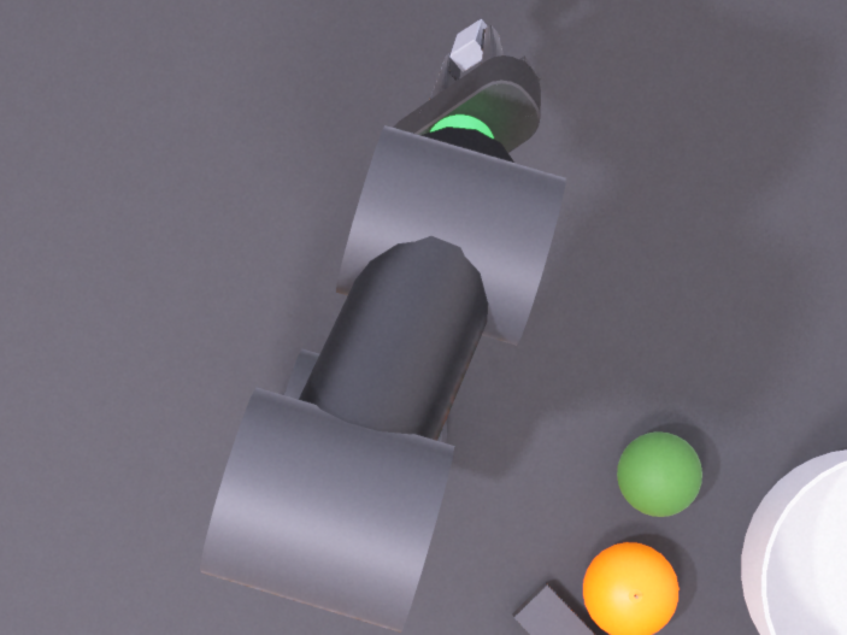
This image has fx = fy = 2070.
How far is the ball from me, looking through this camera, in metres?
Approx. 1.6 meters.
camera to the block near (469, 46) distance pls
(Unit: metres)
Approx. 1.49 meters.
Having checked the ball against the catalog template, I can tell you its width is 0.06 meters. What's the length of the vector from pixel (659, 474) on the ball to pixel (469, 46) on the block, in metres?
Approx. 0.35 meters.
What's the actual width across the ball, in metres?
0.06 meters.
